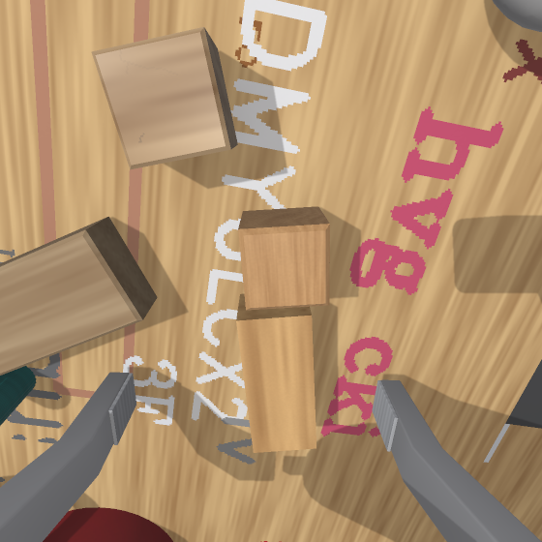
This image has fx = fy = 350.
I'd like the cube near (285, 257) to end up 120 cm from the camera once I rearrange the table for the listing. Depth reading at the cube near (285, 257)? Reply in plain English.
The camera sees the cube near (285, 257) at a depth of 9.3 cm.
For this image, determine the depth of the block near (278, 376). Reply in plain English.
The distance from the camera to the block near (278, 376) is 11.5 cm.
